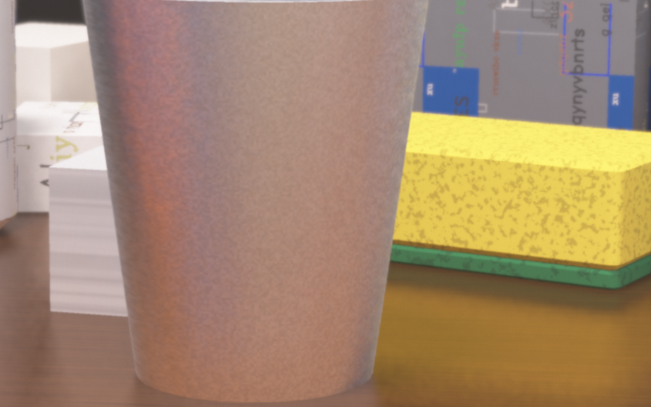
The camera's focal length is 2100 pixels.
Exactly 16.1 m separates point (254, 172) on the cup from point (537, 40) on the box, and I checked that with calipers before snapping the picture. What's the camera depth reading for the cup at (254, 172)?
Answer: It's 19.5 inches away.
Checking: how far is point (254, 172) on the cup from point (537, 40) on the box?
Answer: 16.1 m can't be right. It looks like about 16.1 inches.
